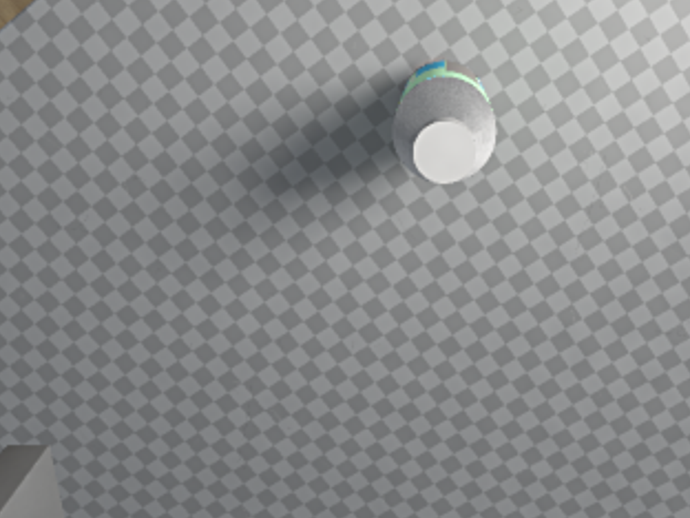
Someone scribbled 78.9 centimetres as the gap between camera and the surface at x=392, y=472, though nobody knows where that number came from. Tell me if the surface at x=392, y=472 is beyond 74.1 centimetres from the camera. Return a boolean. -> False
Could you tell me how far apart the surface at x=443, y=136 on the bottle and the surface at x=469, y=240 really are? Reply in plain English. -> In the real scene, the surface at x=443, y=136 on the bottle and the surface at x=469, y=240 are separated by 21.2 centimetres, point to point.
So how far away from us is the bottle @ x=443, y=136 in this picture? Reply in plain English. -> The camera is separated from the bottle @ x=443, y=136 by 36.8 centimetres.
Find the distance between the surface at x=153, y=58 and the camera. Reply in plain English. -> The distance from the camera to the surface at x=153, y=58 is 55.5 centimetres.
